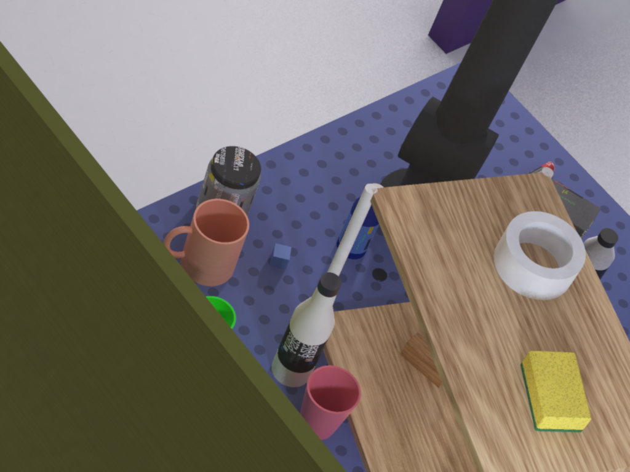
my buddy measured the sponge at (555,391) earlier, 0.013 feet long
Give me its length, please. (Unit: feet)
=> Roughly 0.3 feet. The 0.013 feet figure must have the wrong number or unit.
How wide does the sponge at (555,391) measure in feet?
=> 0.2 feet.
